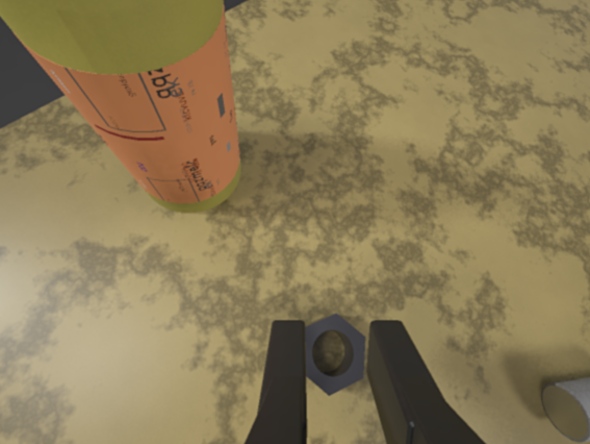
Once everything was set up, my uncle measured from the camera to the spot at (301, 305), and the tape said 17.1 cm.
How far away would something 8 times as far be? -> It works out to 136.8 cm.
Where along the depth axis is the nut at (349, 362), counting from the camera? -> It's 15.3 cm away.
